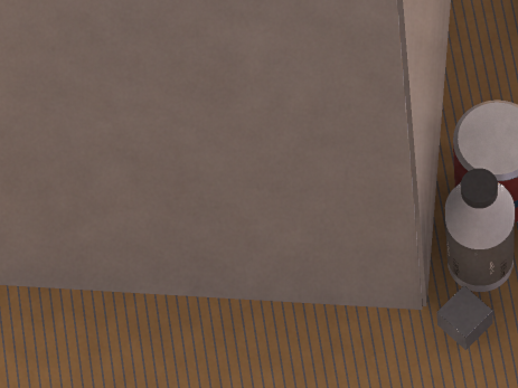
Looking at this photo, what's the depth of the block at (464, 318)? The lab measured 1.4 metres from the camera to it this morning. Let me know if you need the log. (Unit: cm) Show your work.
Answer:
Depth = 140.0 cm (your figure)
No estimate is needed, so the answer is 140.0 cm.
